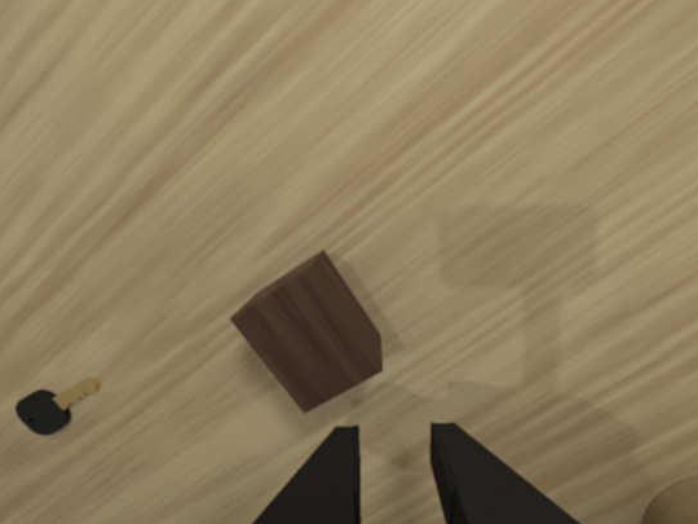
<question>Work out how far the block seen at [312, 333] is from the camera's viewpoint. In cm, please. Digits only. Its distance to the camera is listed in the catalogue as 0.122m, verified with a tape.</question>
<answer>12.2</answer>
